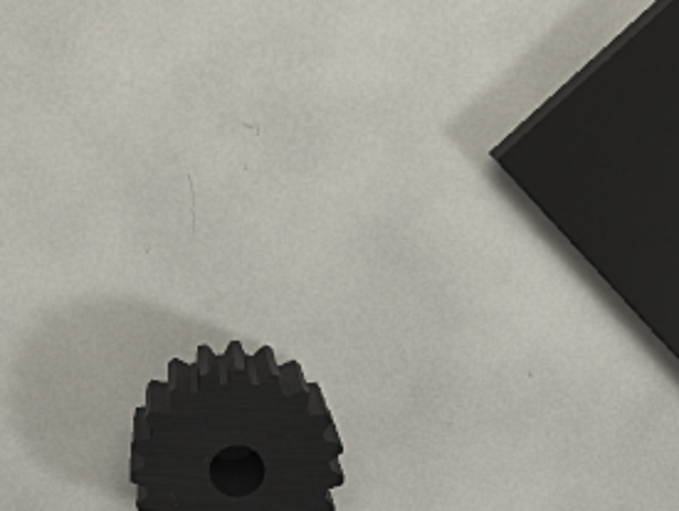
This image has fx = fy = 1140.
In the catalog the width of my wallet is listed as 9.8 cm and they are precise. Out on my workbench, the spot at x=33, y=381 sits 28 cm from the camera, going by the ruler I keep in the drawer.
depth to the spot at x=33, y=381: 28 cm.
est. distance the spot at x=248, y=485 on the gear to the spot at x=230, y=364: 3.1 cm.
